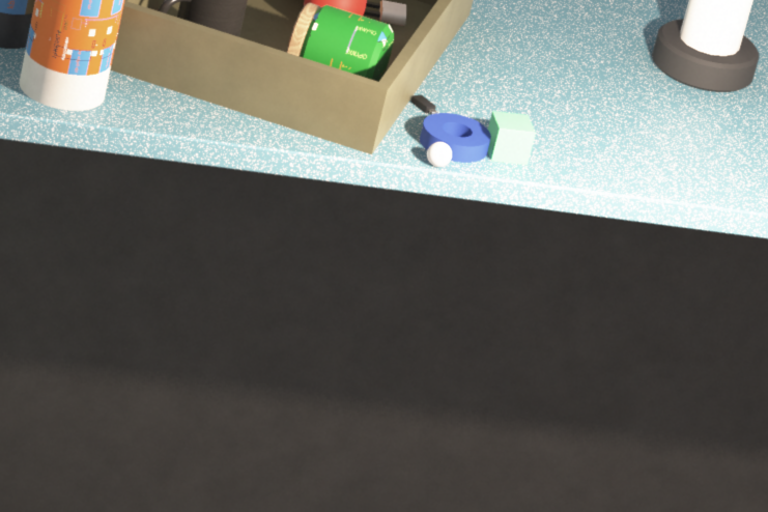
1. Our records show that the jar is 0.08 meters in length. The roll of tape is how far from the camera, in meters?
approx. 3.39 meters
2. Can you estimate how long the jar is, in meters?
0.08 meters
